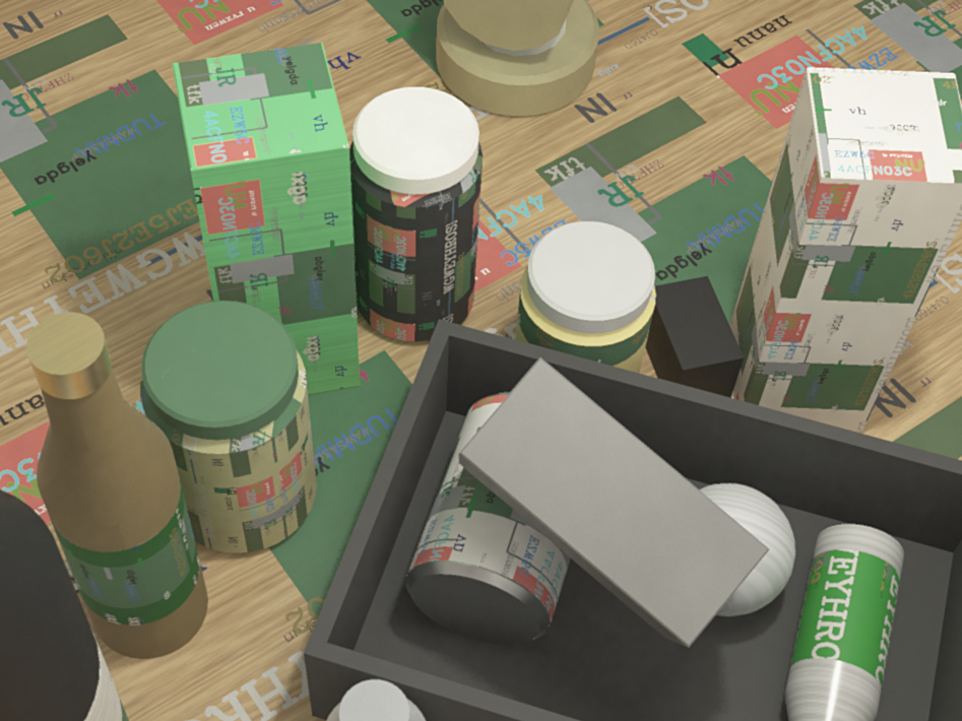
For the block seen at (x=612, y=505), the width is 0.06 meters.
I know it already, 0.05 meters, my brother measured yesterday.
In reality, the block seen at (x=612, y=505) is 0.05 meters wide.
